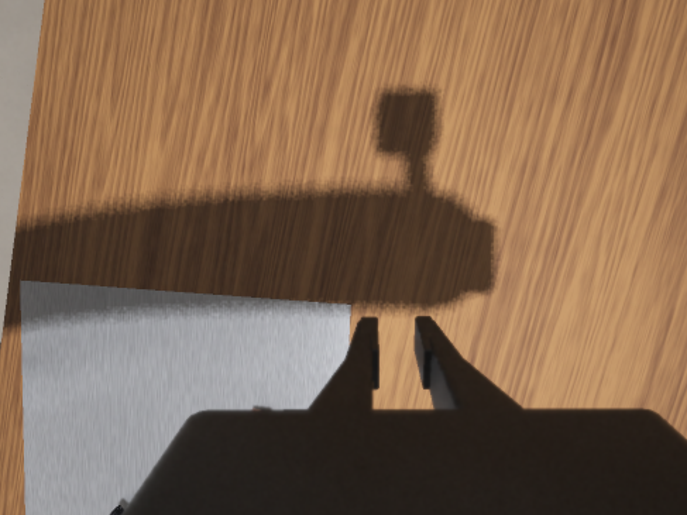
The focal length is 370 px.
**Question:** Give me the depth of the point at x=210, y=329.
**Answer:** 28.6 cm

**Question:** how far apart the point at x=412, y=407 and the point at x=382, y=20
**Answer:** 25.7 cm

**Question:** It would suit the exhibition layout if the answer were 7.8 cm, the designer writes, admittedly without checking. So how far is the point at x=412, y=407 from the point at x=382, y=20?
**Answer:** 25.7 cm

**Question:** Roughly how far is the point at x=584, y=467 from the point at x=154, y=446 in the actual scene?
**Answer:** 33.4 cm

